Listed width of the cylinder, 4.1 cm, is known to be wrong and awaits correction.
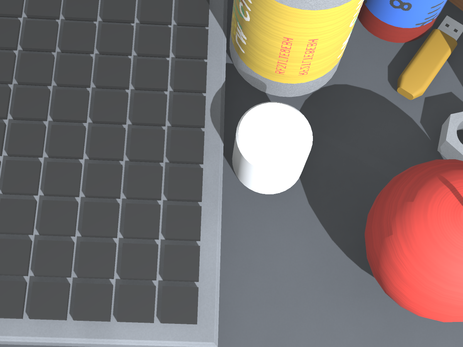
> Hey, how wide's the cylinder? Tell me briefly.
My estimate is 3.4 cm.
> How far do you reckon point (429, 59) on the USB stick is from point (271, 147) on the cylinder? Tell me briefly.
Around 10.9 cm.
